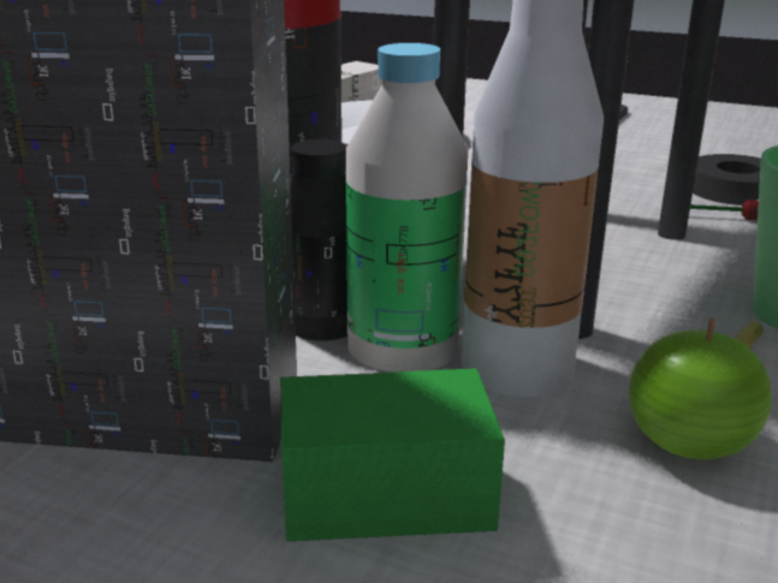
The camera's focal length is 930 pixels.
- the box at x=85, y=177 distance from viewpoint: 38 centimetres
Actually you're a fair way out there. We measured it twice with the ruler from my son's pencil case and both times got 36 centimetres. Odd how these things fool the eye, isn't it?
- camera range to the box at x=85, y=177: 36 centimetres
